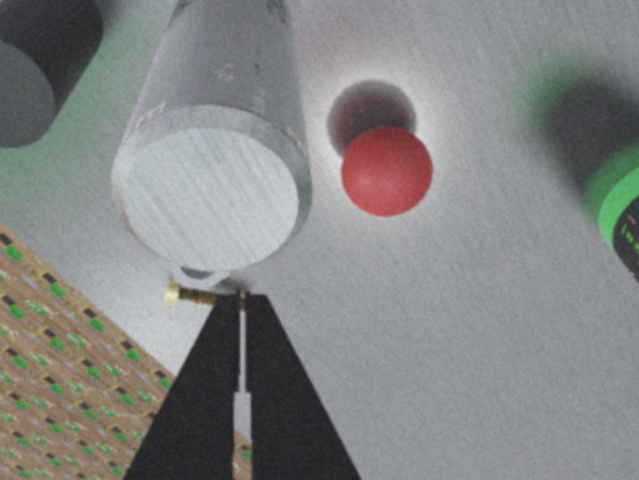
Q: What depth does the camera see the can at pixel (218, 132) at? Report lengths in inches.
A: 5.2 inches
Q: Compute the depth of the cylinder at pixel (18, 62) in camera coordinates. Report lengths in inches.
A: 6.8 inches
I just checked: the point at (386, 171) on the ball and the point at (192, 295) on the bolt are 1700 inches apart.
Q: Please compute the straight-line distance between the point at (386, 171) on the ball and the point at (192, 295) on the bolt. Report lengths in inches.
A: That 1700 inches doesn't fit this picture. I'd estimate 5.7 inches.
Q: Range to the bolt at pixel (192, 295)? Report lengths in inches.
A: 13.2 inches
